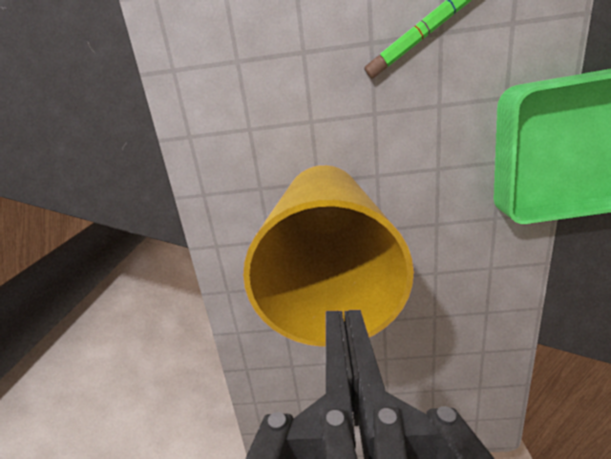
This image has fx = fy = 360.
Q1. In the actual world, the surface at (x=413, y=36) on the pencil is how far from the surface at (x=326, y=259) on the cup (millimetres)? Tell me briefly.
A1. ~152 millimetres

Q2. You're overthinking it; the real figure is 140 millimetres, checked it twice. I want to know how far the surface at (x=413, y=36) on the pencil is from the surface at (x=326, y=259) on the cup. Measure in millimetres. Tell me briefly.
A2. No need to estimate: it's 140 millimetres.

